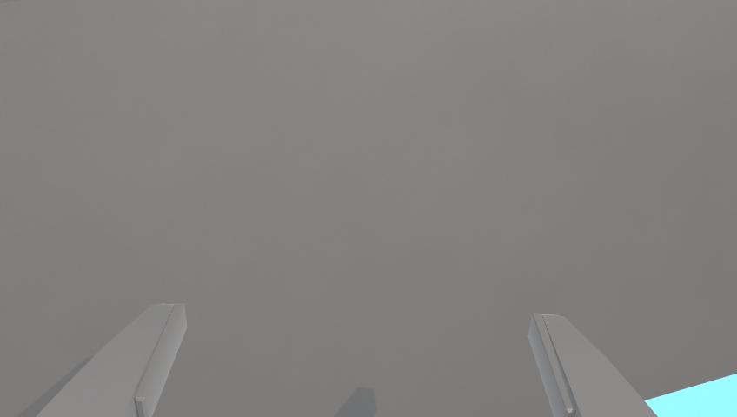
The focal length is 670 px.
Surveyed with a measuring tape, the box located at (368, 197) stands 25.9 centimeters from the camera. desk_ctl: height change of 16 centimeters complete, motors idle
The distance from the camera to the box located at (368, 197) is 25.9 centimeters.
